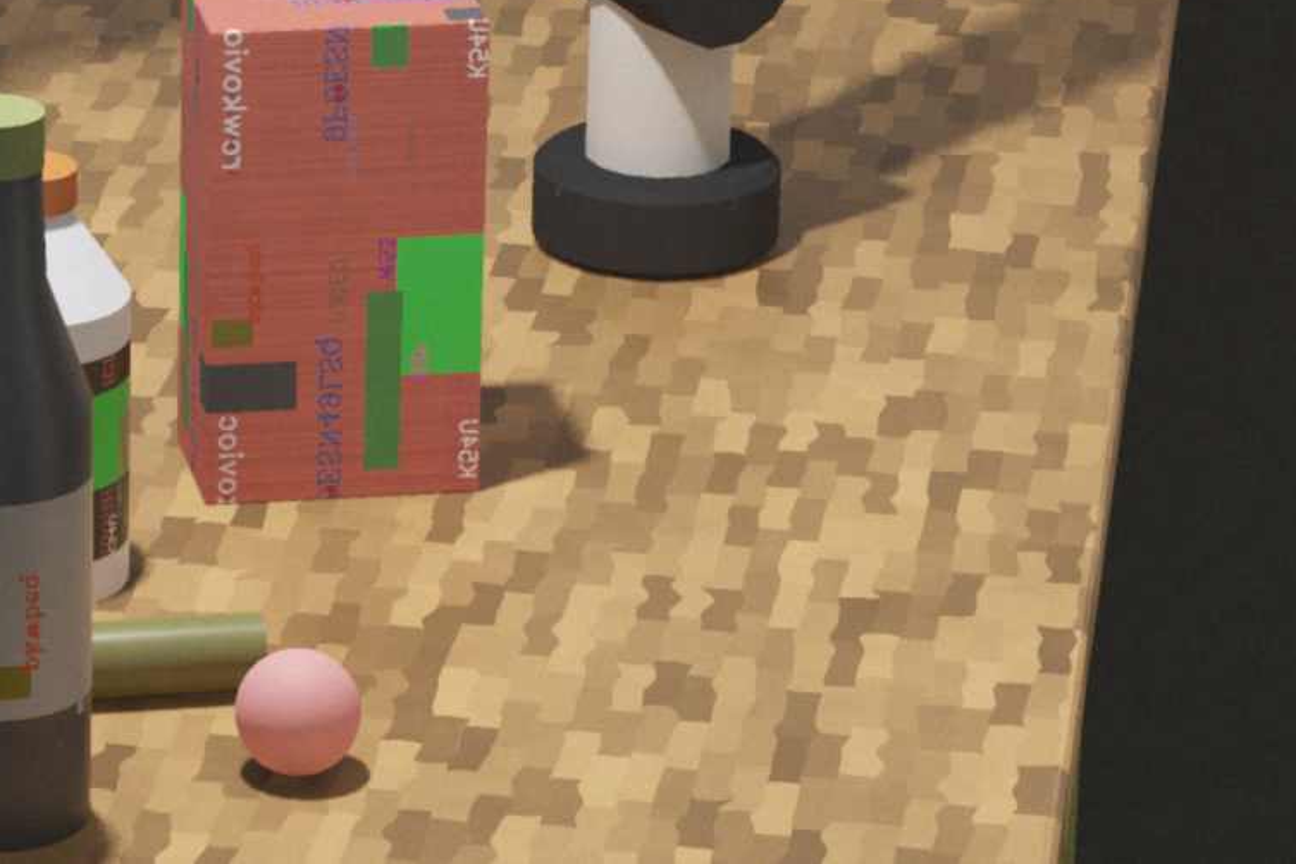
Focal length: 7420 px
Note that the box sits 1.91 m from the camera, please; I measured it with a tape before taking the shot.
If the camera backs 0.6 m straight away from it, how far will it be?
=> 2.51 m
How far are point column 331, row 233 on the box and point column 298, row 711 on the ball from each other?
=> 0.19 m
